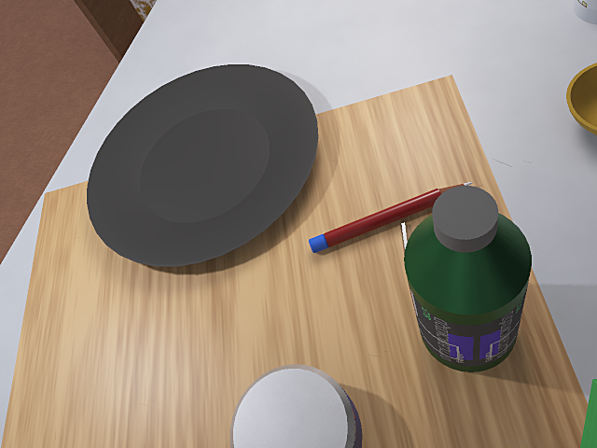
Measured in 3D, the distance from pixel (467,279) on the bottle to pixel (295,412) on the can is 153 millimeters.
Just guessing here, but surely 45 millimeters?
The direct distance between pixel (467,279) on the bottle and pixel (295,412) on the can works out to 153 millimeters.
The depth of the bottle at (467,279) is 266 millimeters.
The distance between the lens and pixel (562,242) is 393 millimeters.
